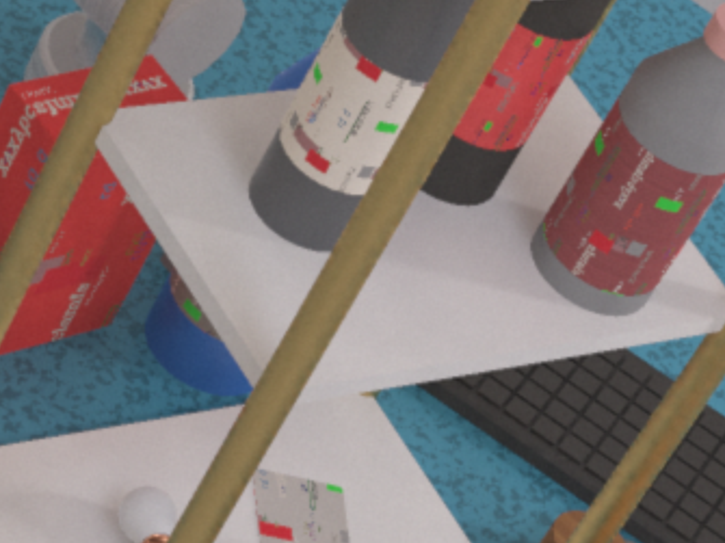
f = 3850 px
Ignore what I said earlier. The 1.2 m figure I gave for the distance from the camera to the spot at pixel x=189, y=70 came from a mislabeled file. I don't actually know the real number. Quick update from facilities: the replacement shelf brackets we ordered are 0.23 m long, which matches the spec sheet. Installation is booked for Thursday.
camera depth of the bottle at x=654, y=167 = 1.84 m.
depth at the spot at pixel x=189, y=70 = 2.25 m.
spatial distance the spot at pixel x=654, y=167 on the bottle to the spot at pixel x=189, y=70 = 0.48 m.
